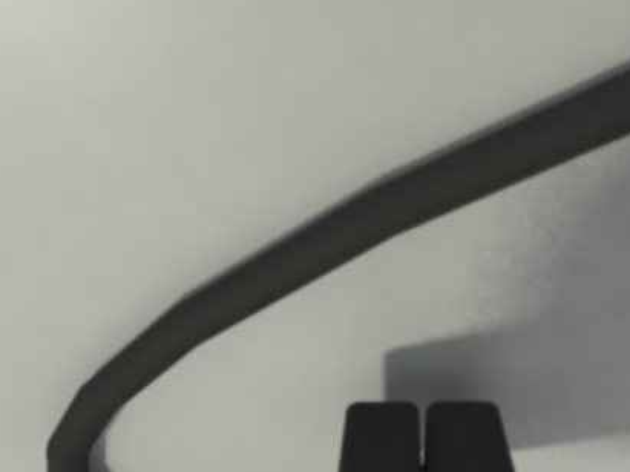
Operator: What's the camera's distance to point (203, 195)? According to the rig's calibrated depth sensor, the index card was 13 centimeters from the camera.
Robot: 8.5 centimeters.
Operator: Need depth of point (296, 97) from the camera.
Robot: 7.6 centimeters.
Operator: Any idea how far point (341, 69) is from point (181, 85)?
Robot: 1.7 centimeters.
